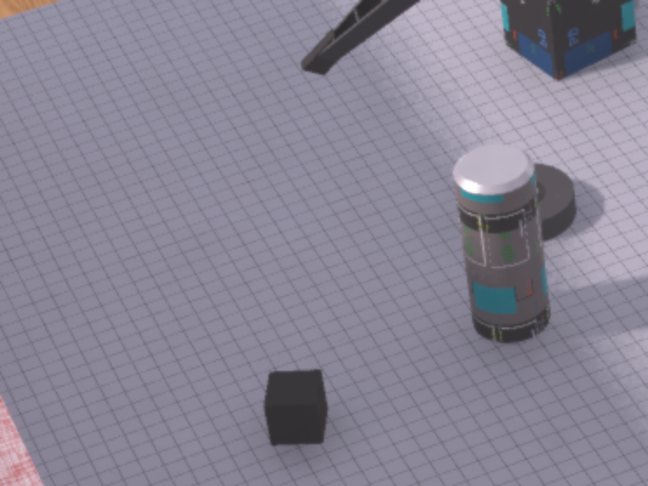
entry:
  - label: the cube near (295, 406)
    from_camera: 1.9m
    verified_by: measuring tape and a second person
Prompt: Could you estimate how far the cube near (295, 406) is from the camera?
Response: 1.9m.

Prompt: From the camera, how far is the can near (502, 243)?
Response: 1.91m.

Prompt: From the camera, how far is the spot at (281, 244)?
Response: 2.09m.

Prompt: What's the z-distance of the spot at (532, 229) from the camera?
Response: 1.92m.

